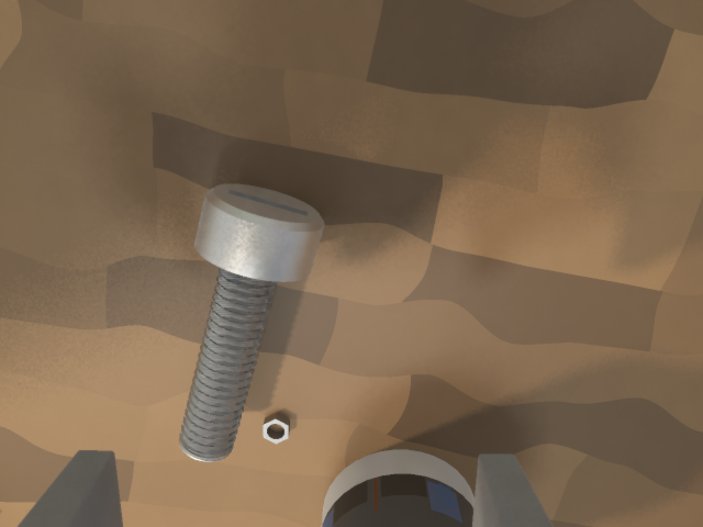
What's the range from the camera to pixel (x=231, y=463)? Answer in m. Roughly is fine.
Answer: 0.25 m from the camera.
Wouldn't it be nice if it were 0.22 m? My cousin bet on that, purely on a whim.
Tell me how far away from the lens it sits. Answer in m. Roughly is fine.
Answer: 0.25 m from the camera.
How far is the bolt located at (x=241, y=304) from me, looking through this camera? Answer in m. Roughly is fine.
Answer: Its depth is about 0.2 m.
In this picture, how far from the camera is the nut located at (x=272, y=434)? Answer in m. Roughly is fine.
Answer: The nut located at (x=272, y=434) sits about 0.24 m away.
